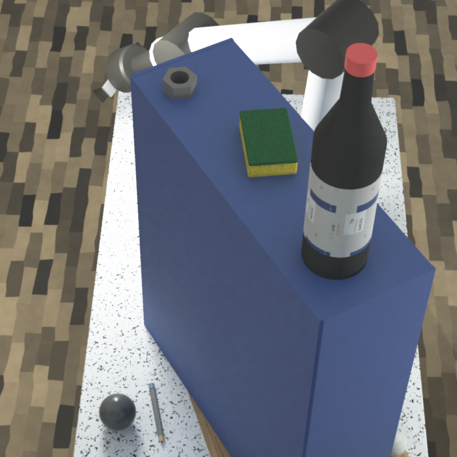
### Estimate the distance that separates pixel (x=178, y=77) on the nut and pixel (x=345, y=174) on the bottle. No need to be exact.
0.4m

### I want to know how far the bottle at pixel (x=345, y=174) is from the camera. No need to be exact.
1.2m

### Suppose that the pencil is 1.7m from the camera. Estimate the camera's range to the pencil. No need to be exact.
1.7m

